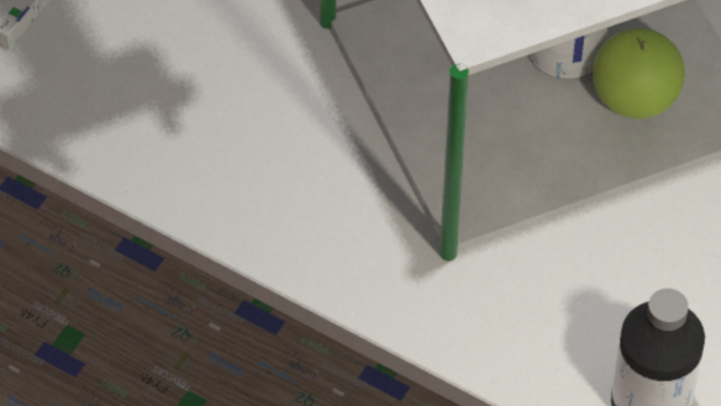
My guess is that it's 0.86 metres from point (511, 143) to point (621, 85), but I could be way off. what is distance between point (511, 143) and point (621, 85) 0.11 metres
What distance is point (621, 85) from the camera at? 2.48 metres
